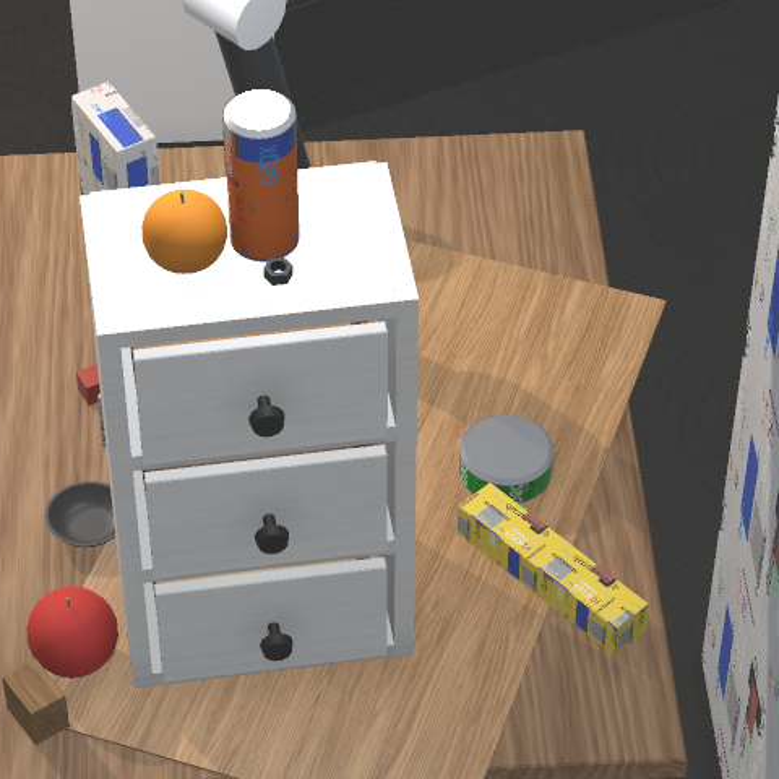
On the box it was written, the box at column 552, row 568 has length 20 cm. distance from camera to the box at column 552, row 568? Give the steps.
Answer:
Physical size ≈ 20.0 cm (your figure)
Edges: (466, 501), (638, 635)
Apparent size = sqrt((638 - 466)^2 + (635 - 501)^2) = 218 px
Focal length ≈ 2830 px
Depth = focal length * physical size / apparent size = 2830 * 20.0 / 218 = 259.6 cm
